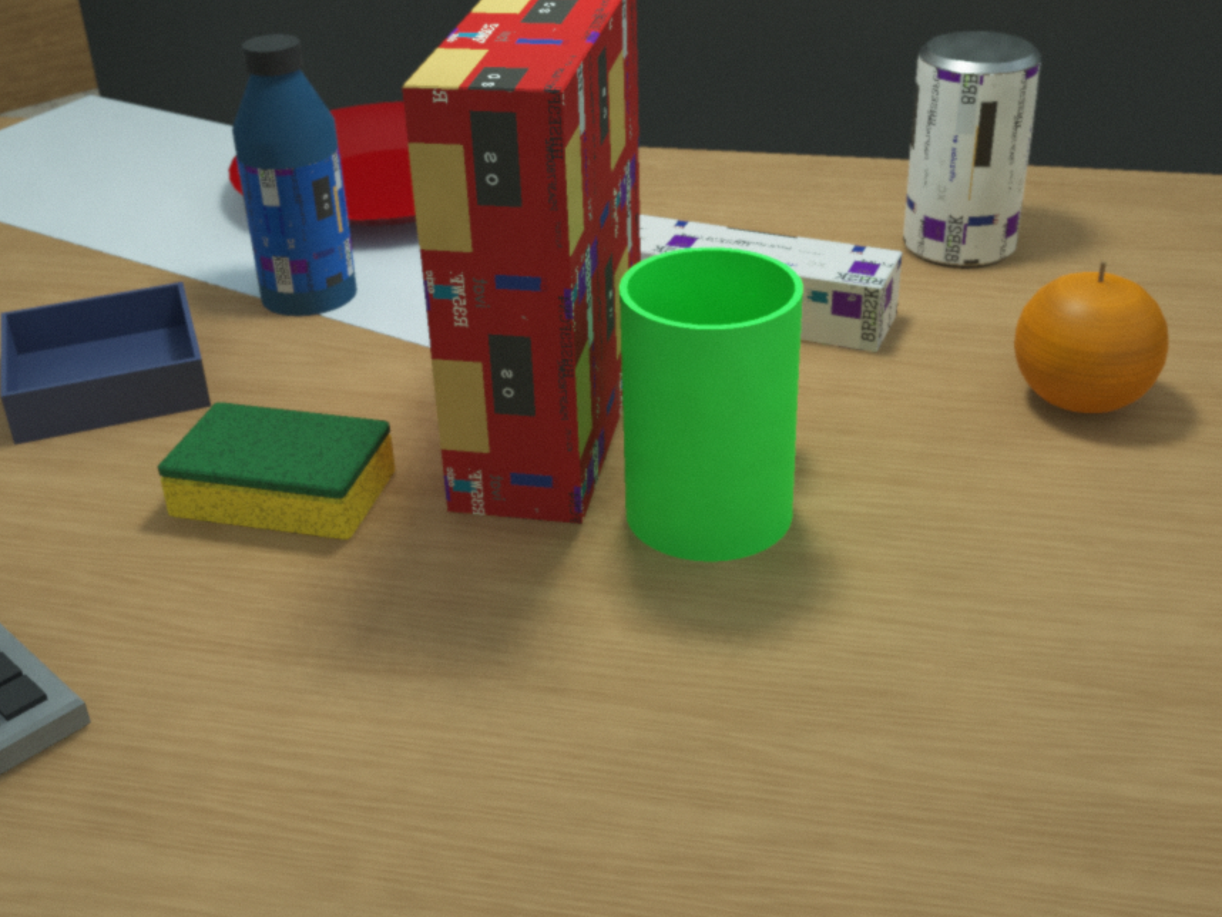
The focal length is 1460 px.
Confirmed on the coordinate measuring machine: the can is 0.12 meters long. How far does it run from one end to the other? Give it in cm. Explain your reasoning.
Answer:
True size ≈ 12.0 cm (your figure)
So the length is 12.0 cm.
